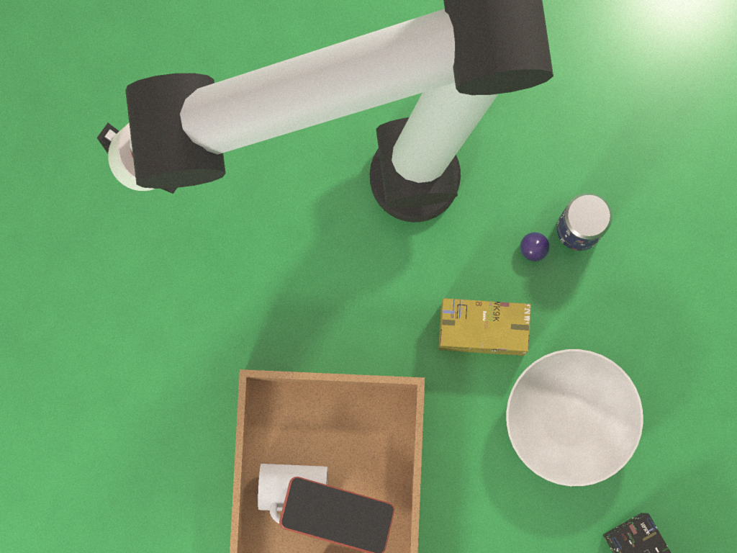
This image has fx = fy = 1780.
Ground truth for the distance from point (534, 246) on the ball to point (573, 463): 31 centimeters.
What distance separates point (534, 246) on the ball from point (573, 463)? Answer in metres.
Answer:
0.31 metres
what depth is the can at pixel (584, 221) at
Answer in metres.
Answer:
~2.44 metres
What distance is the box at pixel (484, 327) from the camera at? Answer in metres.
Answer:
~2.47 metres
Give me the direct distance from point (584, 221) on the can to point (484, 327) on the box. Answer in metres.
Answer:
~0.2 metres
